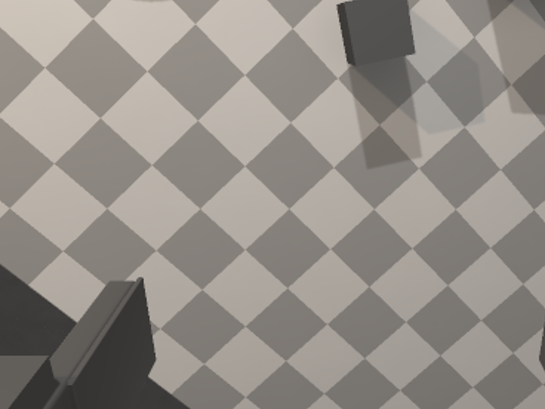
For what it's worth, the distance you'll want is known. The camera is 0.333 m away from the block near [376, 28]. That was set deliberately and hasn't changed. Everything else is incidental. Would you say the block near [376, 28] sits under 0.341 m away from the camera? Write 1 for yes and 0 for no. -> 1
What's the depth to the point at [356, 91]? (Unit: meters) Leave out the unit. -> 0.383
